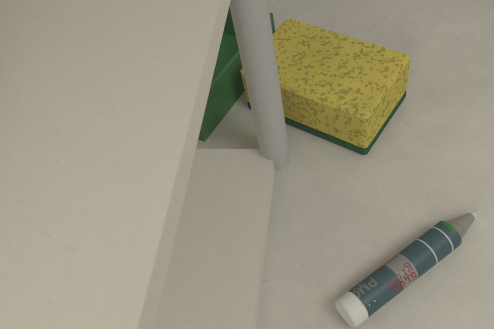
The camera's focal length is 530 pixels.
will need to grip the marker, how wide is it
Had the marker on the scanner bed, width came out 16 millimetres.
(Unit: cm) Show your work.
Actual size ≈ 1.6 cm (your figure)
So the width is 1.6 cm.
